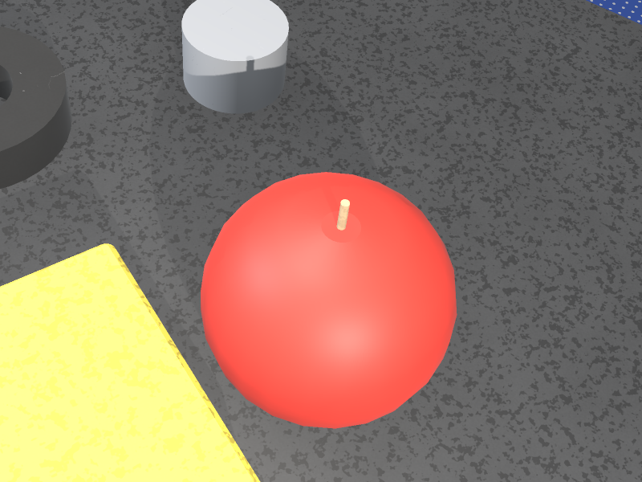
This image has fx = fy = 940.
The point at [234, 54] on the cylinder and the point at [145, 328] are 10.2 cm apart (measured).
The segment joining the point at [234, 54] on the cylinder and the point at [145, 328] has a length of 10.2 cm.
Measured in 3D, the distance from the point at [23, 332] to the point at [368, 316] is 8.2 cm.
